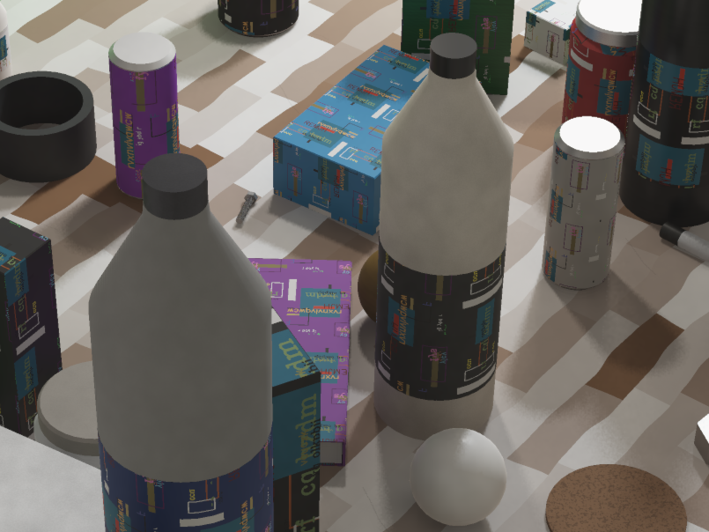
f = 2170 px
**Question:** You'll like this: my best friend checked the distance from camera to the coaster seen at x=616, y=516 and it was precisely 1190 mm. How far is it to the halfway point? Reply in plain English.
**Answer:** That comes to 595 mm.

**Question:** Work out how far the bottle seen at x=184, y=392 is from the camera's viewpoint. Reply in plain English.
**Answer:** The bottle seen at x=184, y=392 is at a depth of 809 mm.

